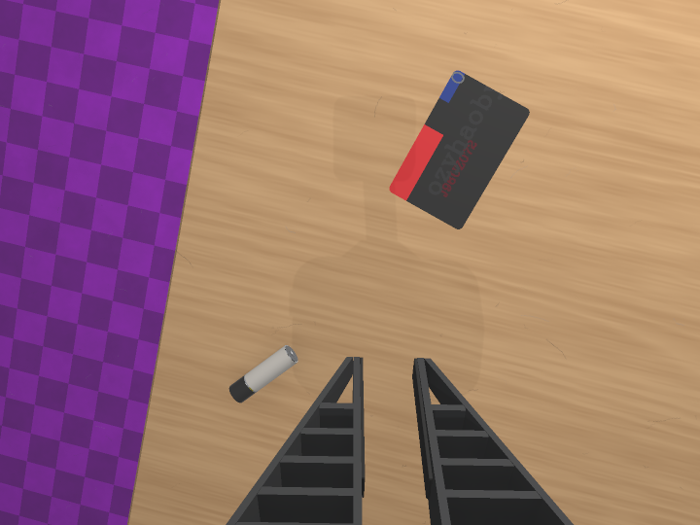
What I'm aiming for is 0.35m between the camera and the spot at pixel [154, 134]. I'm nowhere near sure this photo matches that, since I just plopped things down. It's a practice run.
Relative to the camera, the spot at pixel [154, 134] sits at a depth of 1m.
